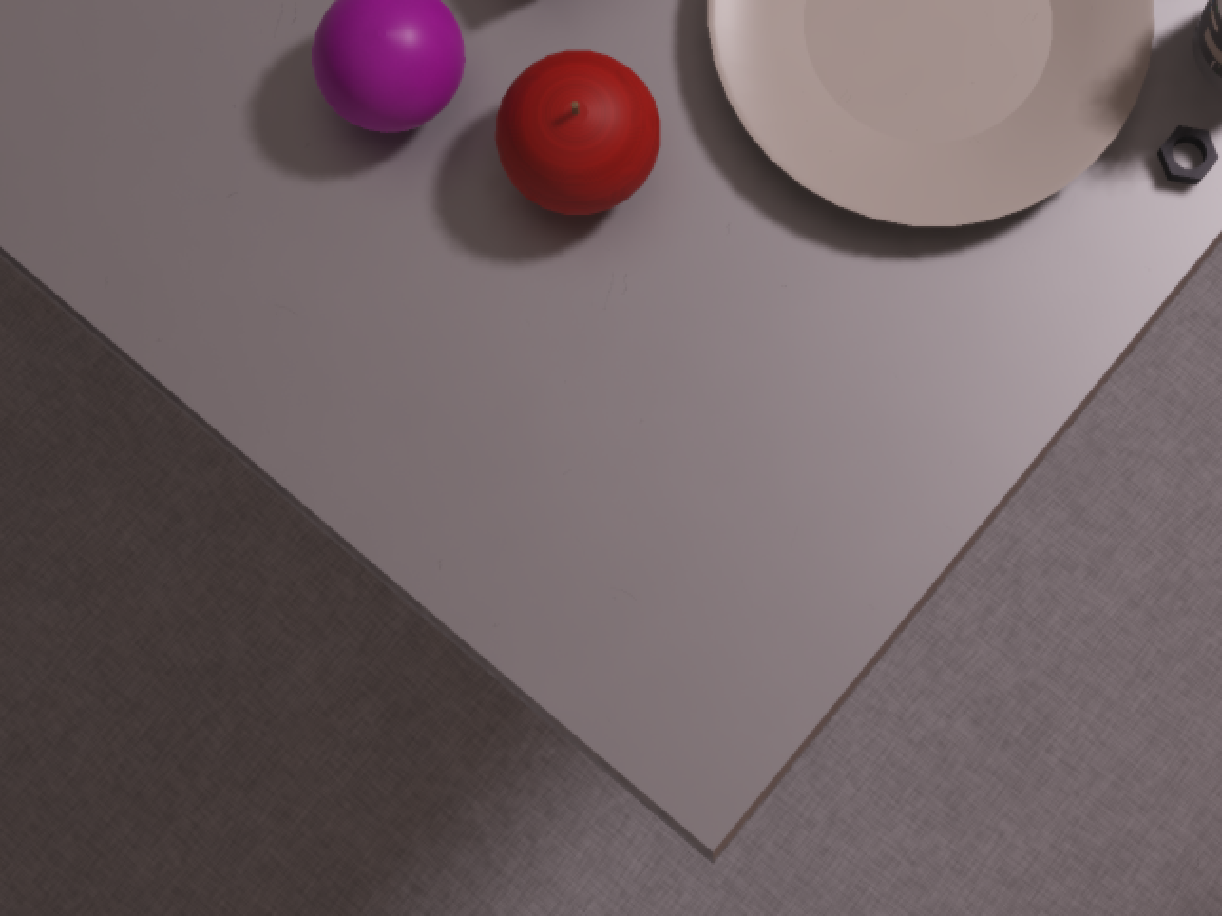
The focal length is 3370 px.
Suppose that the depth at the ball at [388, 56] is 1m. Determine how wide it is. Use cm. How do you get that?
Distance = 100.0 cm (given)
Opposite edges: (334, 2), (441, 109)
Size in pixels = √((441 − 334)² + (109 − 2)²) = 151 px
True size = distance × size in pixels ÷ focal length = 100.0 × 151 ÷ 3370 = 4.5 cm
